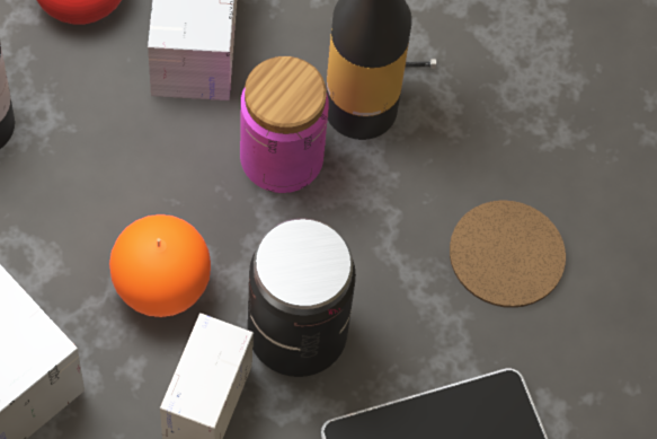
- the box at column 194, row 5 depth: 1.53 metres
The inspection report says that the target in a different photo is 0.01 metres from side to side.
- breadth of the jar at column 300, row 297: 0.07 metres
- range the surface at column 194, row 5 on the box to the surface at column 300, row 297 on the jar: 0.29 metres
